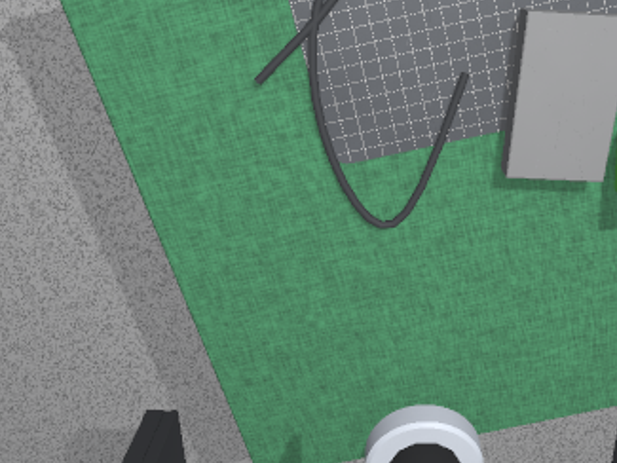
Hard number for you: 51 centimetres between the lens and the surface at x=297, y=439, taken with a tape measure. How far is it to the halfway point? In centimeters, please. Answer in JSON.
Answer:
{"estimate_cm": 25.5}
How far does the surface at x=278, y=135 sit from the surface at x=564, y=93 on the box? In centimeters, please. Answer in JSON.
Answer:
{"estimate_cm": 17.8}
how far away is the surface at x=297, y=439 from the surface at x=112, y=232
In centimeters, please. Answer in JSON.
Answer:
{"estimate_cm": 104.2}
